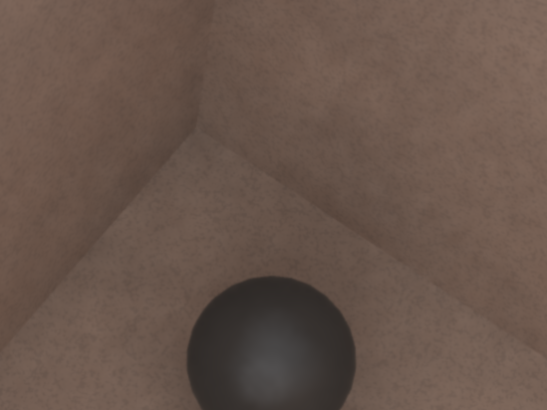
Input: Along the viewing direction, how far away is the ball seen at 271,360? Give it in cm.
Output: 53.5
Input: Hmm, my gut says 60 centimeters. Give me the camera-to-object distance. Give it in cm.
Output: 53.5
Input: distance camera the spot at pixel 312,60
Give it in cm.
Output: 55
